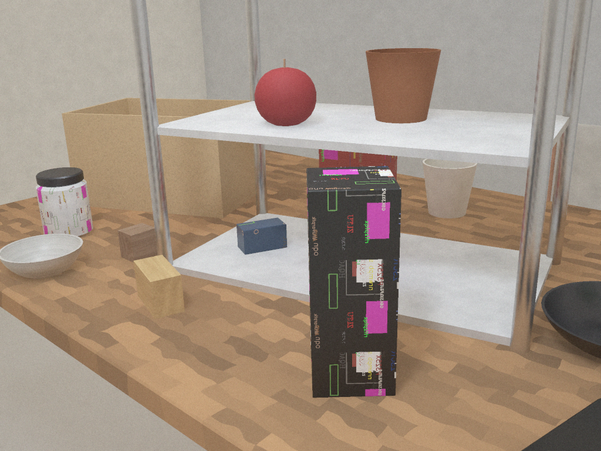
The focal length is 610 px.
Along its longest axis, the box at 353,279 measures 20.5 centimeters.
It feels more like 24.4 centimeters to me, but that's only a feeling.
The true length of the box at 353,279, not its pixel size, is 20.5 centimeters.
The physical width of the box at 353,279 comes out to 7.5 centimeters.
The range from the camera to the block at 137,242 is 85.9 centimeters.
